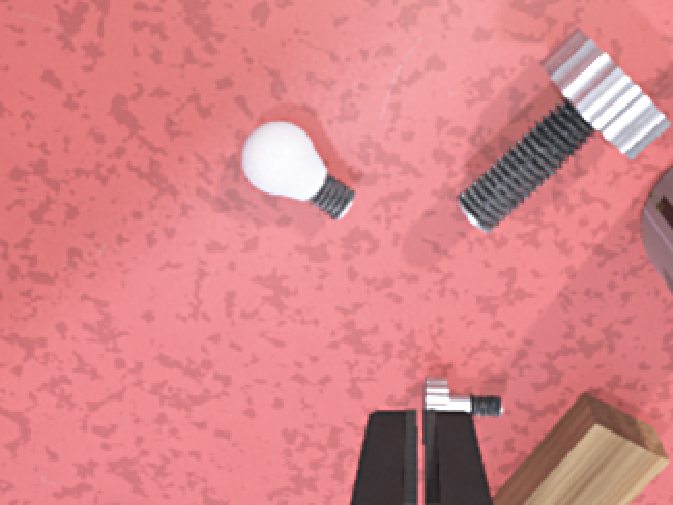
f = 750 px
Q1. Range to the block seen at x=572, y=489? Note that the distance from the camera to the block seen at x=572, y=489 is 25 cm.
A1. 25 cm

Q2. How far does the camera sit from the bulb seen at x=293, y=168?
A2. 20 cm

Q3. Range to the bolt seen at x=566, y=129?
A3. 18.6 cm

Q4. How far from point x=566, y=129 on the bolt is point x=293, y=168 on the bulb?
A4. 7.2 cm

